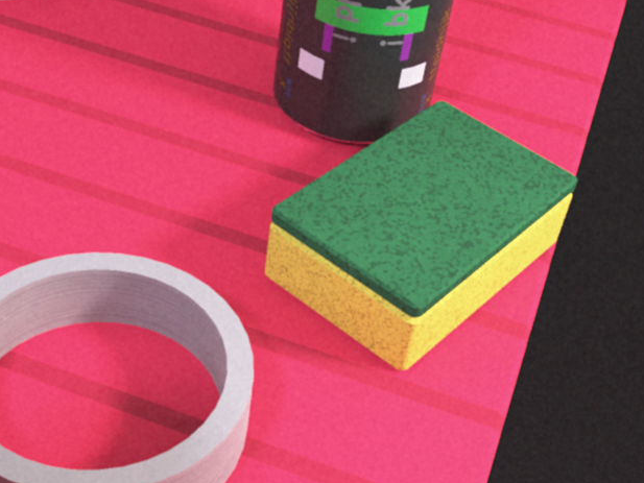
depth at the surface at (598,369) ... 62.1 inches
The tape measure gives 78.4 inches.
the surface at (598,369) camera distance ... 78.4 inches
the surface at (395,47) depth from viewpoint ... 20.7 inches
